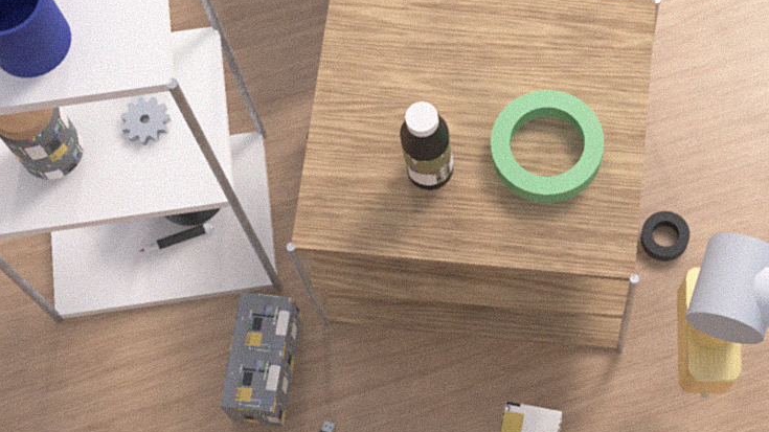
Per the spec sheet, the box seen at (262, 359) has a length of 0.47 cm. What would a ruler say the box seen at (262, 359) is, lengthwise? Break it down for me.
0.47 cm can't be right, so I'll go by the picture.
Distance from the camera: about 171.6 cm
Endpoints: (250, 422), (272, 294)
Span in the image = sqrt((272 - 250)^2 + (422 - 294)^2) = 130 px
Focal length: about 1530 px
Real span = distance from the camera * span in the image / focal length = 171.6 * 130 / 1530 = 14.6 cm
